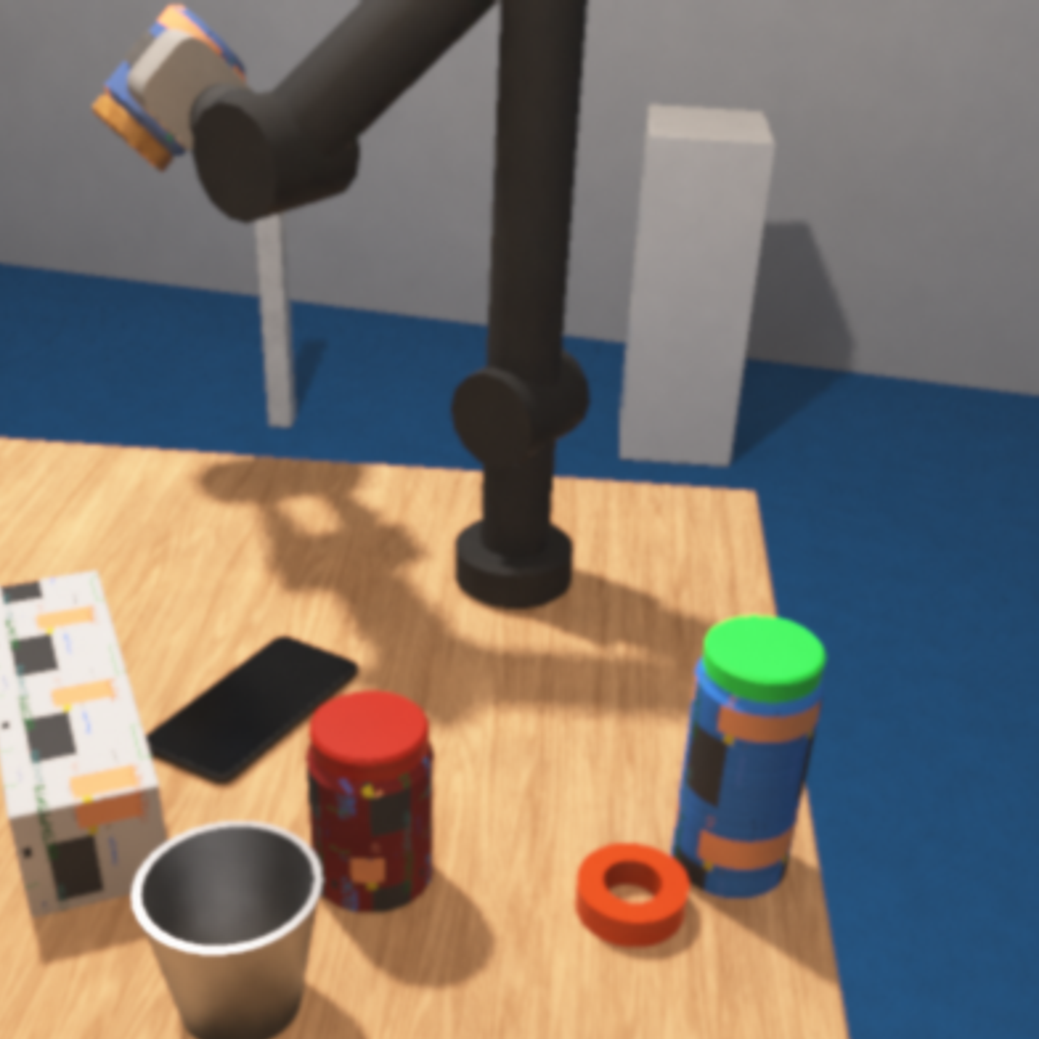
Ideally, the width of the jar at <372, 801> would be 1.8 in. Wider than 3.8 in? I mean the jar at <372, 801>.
no
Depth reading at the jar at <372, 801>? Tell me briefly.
Roughly 25.8 in from the viewpoint.
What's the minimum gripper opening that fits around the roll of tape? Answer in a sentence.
My estimate is 2.3 in.
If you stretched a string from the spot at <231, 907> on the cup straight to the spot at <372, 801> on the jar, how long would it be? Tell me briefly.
3.5 in
